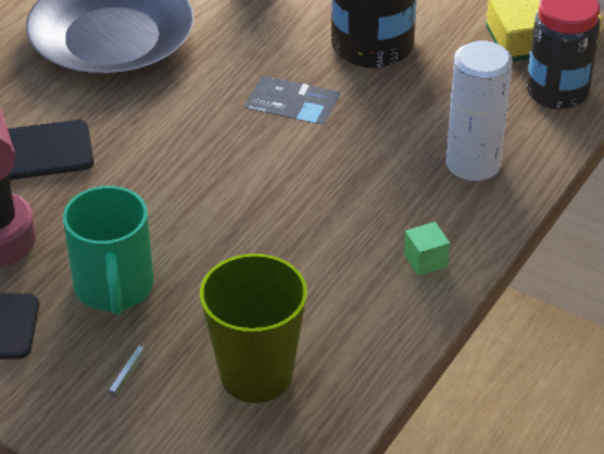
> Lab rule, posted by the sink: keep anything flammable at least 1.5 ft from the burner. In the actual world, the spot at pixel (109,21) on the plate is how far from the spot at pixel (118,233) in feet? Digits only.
1.2
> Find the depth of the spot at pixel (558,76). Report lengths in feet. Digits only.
5.3
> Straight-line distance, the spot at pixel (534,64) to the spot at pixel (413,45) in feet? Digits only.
0.5
